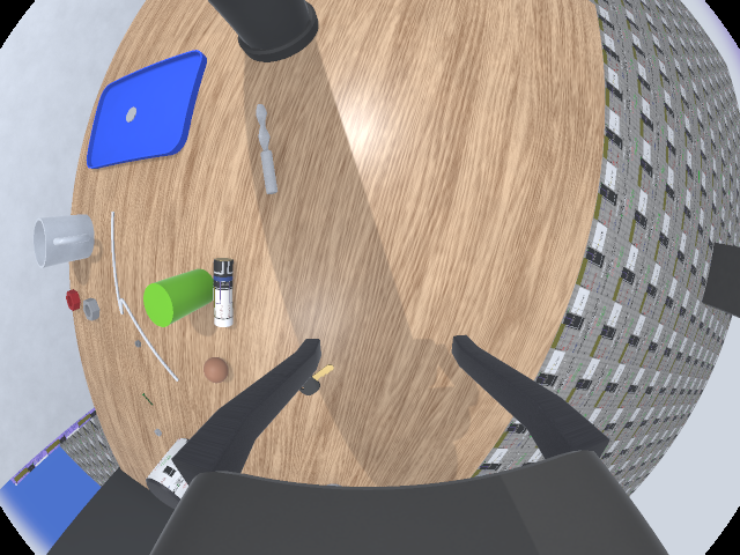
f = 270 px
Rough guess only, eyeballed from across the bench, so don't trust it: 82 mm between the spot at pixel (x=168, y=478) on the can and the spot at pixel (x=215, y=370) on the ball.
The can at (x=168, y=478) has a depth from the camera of 228 mm.
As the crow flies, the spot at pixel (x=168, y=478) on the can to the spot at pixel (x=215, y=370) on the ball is 212 mm.
